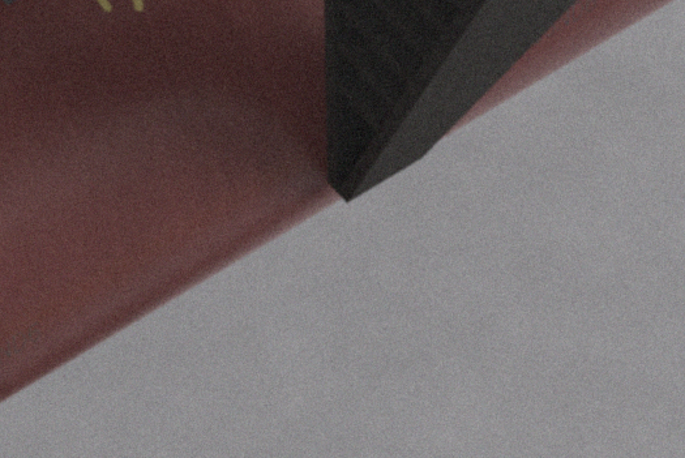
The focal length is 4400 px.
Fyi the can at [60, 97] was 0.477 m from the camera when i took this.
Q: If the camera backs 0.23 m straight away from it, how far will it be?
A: 0.707 m.
